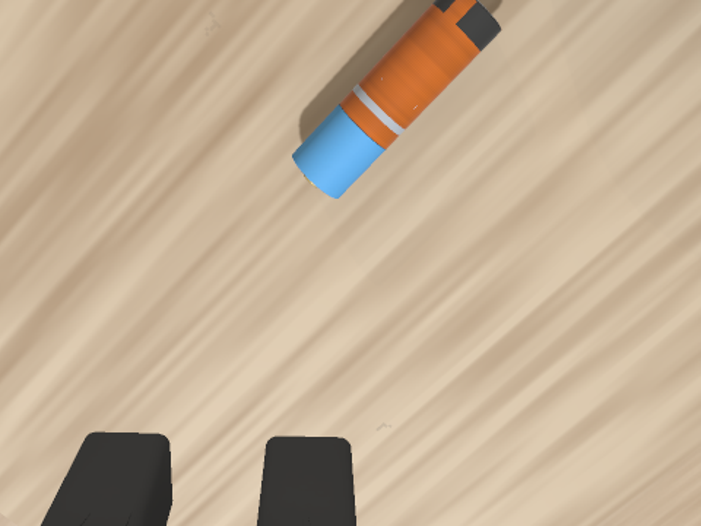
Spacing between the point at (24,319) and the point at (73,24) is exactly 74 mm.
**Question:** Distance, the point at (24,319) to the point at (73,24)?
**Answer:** 74 mm.

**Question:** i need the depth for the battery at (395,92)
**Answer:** Approximately 161 mm.

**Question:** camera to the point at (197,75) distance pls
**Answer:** Approximately 174 mm.

